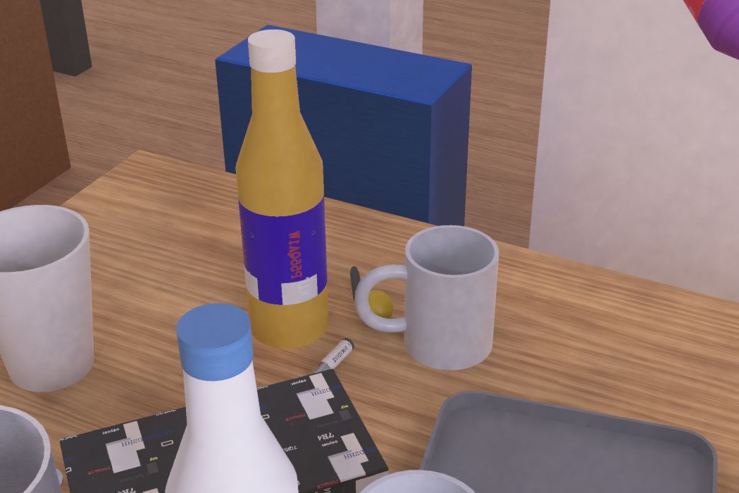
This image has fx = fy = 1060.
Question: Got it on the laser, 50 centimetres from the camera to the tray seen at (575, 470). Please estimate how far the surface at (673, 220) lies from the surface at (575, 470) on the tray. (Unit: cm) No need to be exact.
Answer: roughly 110 centimetres

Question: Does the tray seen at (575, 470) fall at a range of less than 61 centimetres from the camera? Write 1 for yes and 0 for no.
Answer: 1

